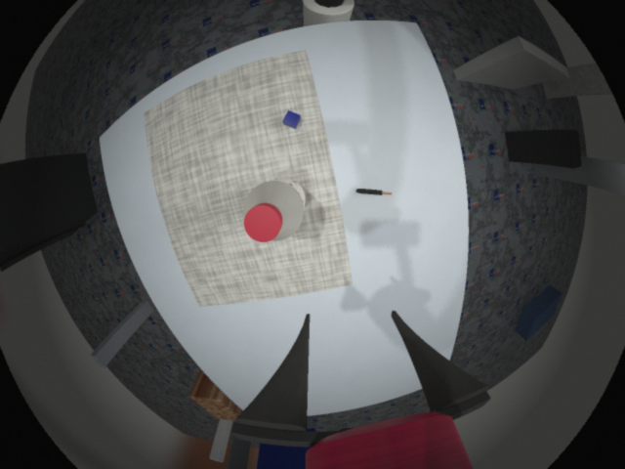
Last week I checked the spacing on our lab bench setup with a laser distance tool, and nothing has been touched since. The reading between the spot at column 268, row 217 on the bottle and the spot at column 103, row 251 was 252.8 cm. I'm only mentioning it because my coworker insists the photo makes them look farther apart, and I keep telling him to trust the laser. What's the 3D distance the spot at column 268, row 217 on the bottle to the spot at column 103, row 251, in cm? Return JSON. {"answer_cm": 252.8}
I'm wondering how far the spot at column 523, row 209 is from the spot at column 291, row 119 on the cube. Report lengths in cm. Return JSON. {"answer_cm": 246.2}
